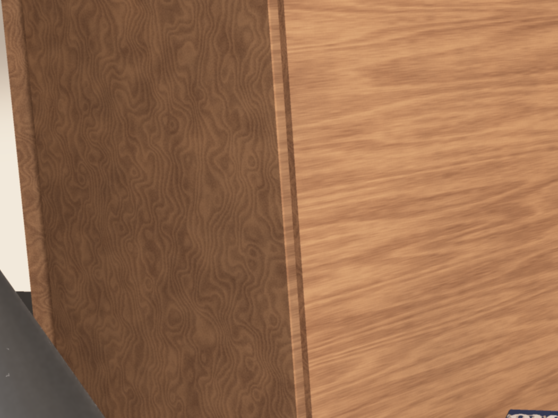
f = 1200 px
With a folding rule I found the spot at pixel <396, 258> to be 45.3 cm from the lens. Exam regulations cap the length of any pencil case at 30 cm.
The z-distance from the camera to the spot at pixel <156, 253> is 47.9 cm.
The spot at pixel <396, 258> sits 45.3 cm from the camera.
